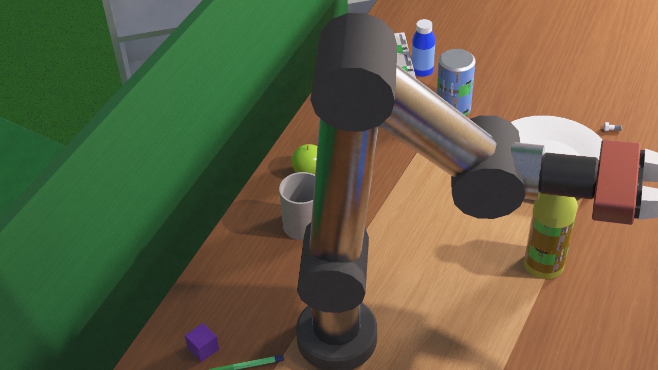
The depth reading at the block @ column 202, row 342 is 4.6 ft.
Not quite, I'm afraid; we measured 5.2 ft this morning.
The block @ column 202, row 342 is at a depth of 5.2 ft.
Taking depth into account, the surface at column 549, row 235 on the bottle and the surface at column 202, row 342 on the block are 2 ft apart.
